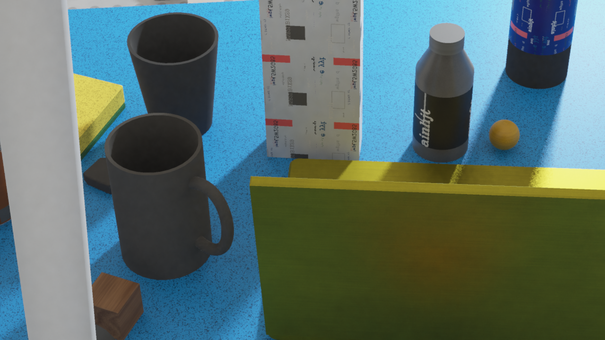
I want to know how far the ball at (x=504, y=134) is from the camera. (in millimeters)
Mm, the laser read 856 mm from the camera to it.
856
